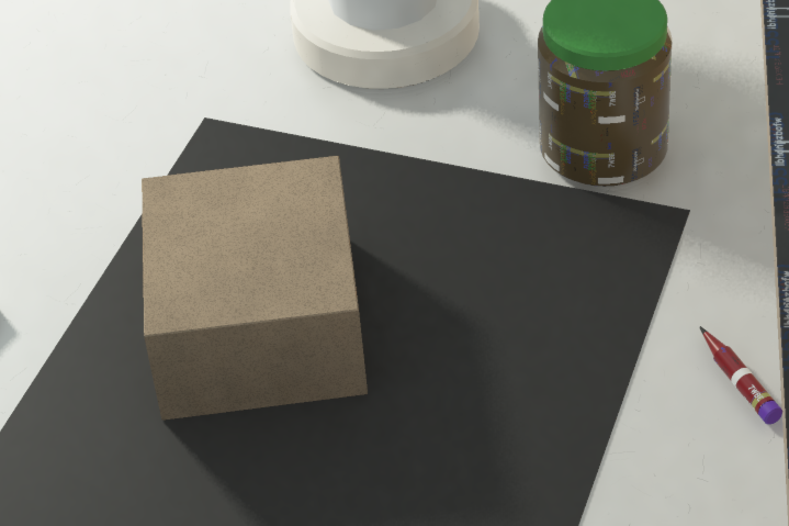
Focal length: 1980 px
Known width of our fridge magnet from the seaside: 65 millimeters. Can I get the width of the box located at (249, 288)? about 126 millimeters
